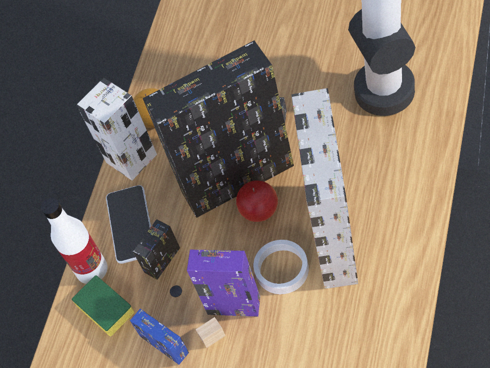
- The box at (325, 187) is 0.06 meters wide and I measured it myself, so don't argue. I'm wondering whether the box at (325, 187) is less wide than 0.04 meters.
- no
